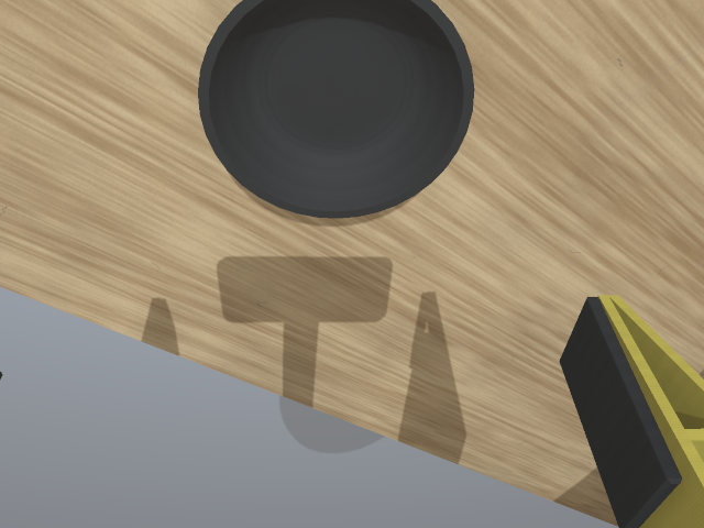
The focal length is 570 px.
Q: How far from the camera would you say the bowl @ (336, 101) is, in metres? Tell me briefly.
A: About 0.18 m.
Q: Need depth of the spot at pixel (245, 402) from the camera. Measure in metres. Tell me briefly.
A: Depth: 1.714 m.
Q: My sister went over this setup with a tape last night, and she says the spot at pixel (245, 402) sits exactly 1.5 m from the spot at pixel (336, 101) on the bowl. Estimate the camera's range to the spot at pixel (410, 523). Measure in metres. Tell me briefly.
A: Depth: 2.195 m.
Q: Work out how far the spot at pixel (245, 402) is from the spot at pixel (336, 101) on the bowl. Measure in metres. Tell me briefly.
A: Using the given value, 1.5 m.
